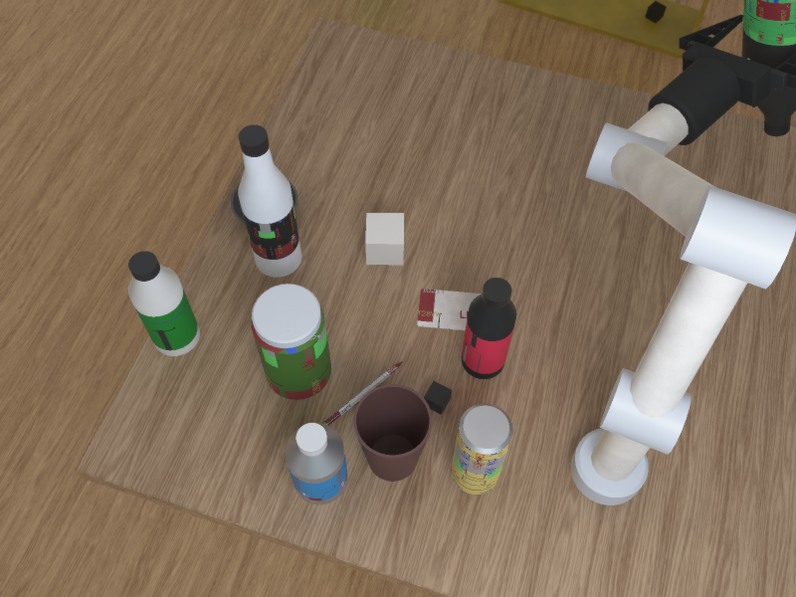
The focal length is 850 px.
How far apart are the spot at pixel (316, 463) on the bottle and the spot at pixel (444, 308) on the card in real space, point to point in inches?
11.4 in
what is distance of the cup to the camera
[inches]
37.3 in
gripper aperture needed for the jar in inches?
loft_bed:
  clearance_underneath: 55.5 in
2.9 in
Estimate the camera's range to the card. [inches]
41.1 in
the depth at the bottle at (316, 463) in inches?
33 in
